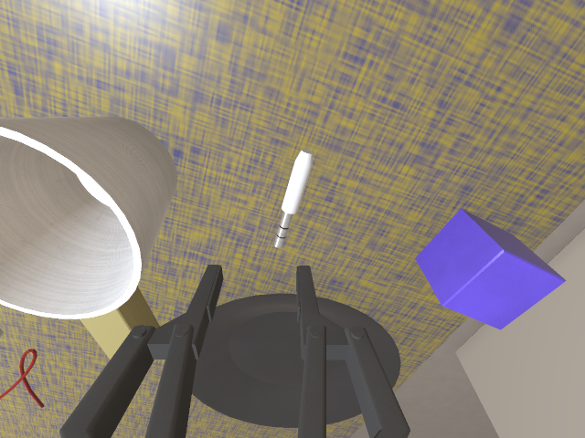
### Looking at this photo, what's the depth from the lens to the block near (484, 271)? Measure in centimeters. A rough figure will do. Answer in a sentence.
The depth is 15 centimetres.

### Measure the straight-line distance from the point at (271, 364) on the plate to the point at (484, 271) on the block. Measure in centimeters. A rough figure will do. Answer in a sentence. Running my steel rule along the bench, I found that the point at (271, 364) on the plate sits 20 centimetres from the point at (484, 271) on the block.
I get 20 centimetres.

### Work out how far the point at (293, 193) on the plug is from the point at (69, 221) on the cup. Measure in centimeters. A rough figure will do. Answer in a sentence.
It comes to 13 centimetres.

